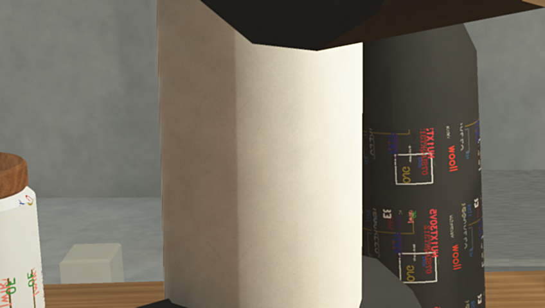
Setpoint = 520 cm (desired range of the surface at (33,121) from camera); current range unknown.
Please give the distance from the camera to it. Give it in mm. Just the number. 4324
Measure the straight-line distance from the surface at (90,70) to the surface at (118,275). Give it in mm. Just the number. 1660
